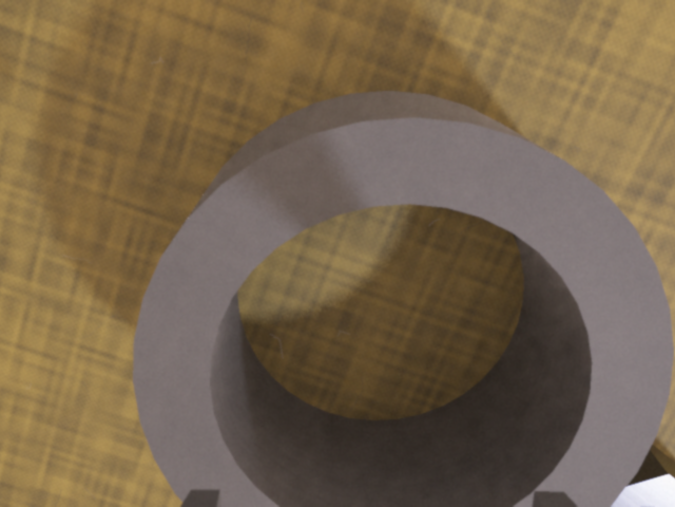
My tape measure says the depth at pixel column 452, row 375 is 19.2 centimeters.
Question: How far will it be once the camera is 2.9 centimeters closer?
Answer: 16.3 centimeters

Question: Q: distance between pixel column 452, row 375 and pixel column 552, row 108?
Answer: Around 7.5 centimeters

